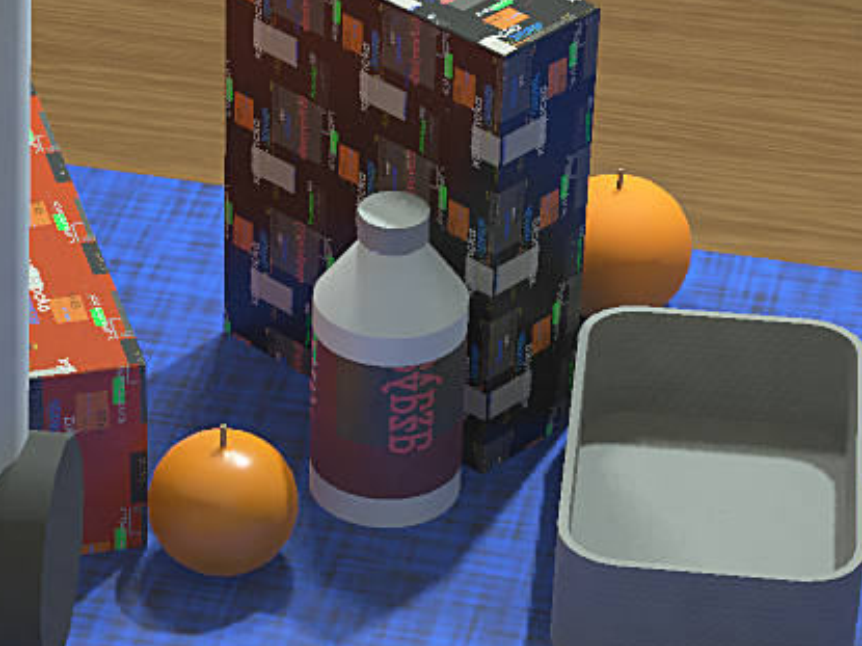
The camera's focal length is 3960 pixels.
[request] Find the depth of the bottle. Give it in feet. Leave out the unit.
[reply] 5.5
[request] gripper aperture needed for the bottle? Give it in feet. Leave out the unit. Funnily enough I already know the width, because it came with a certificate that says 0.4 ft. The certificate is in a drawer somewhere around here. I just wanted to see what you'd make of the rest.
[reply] 0.4
